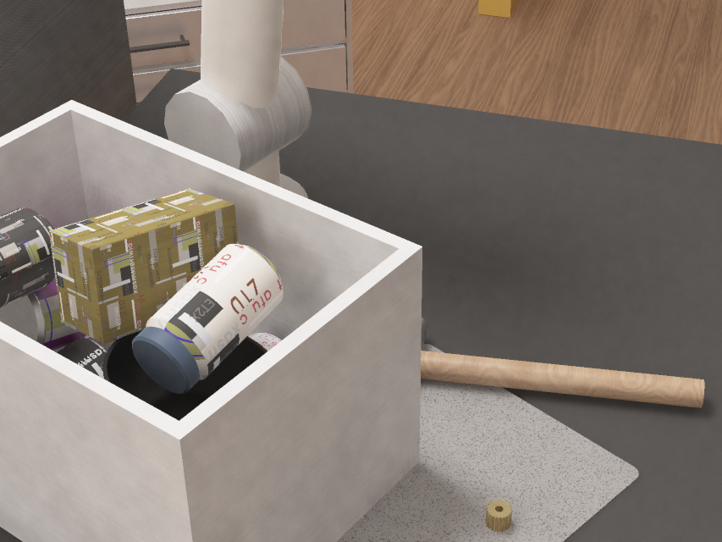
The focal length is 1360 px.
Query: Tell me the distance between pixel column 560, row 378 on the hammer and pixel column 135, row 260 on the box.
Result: 15.8 inches
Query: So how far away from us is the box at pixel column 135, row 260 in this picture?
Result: 39.8 inches
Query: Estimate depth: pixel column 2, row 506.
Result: 42 inches
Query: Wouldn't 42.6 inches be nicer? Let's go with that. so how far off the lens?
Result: 42 inches
